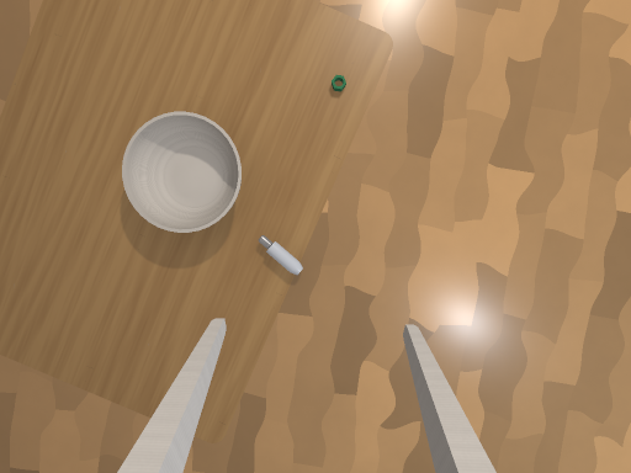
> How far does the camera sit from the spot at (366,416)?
Roughly 32.2 cm
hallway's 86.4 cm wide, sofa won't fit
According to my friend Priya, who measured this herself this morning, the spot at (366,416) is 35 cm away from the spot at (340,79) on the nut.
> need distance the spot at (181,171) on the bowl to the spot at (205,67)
Roughly 10.8 cm
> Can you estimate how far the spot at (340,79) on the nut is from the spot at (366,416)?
35 cm
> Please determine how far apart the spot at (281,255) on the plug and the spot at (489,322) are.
Roughly 22.7 cm
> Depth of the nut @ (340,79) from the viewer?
Roughly 30.1 cm
